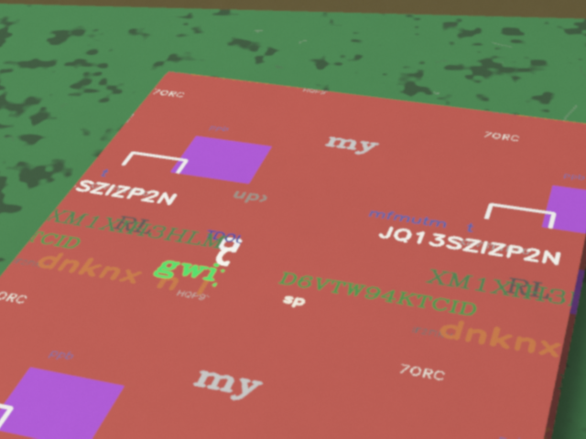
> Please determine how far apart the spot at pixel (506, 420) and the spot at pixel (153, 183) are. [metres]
approximately 0.109 meters
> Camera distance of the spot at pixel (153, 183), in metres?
approximately 0.29 meters
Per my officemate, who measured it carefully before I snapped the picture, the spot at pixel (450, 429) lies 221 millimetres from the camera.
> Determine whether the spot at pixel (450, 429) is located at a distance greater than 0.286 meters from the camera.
nope
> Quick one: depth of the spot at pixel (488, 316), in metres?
approximately 0.246 meters
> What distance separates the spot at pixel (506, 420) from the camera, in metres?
approximately 0.222 meters
